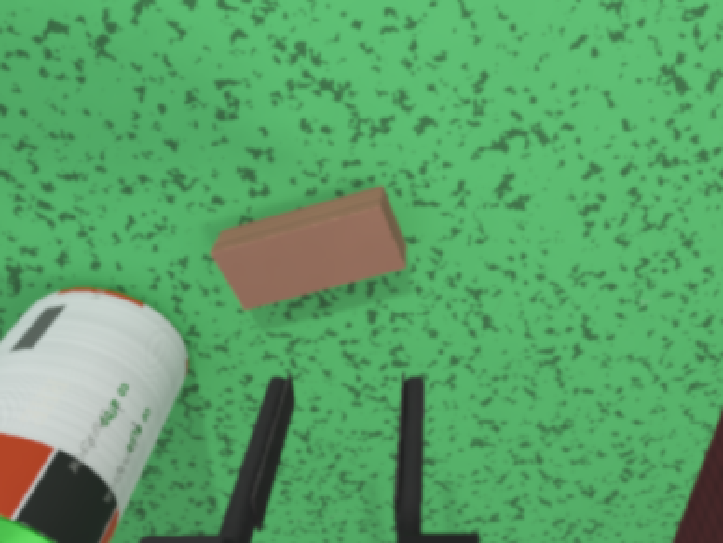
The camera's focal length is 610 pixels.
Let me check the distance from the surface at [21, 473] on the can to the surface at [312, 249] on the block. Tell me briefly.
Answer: It's about 11.6 centimetres.
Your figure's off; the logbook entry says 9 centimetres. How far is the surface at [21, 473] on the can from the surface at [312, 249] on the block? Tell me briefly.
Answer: Using the given value, 9 centimetres.
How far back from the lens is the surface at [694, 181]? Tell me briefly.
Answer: 17.9 centimetres.
